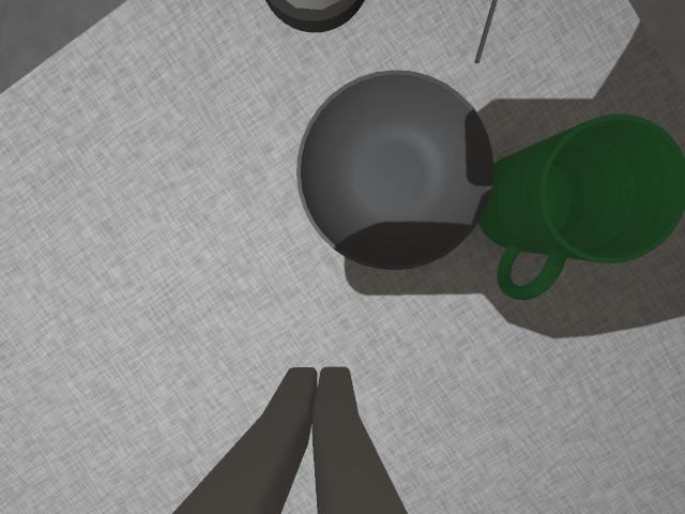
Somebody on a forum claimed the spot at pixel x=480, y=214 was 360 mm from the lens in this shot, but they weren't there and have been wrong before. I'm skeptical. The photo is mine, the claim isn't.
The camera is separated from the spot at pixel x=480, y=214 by 270 mm.
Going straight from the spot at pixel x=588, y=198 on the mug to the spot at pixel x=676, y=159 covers 81 mm.
